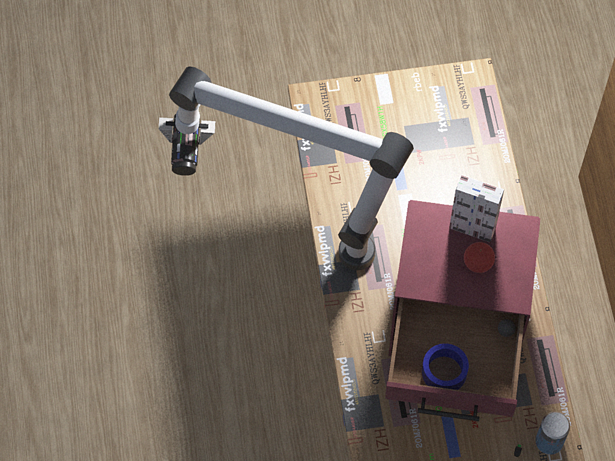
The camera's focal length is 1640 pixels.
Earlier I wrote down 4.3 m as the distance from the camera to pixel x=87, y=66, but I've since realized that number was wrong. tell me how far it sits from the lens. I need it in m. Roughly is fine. 5.3
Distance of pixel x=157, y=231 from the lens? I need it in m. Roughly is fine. 5
